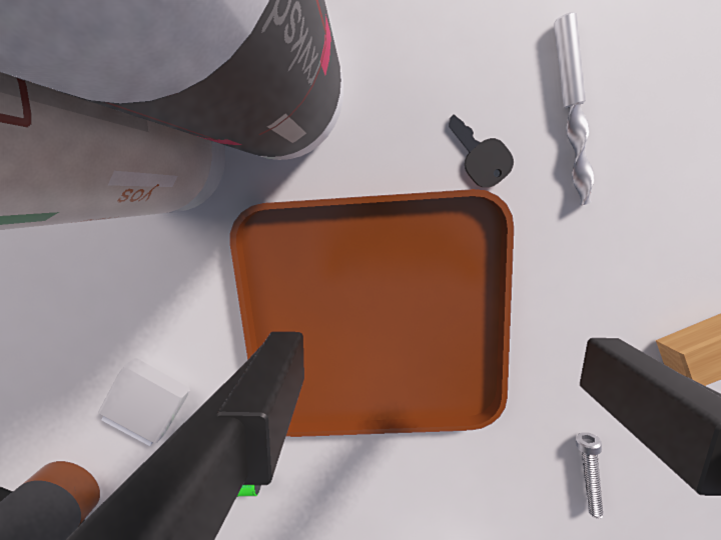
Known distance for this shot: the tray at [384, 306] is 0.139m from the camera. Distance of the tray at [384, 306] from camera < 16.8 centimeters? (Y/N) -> Y
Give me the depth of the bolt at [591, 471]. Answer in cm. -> Approx. 14.9 centimeters
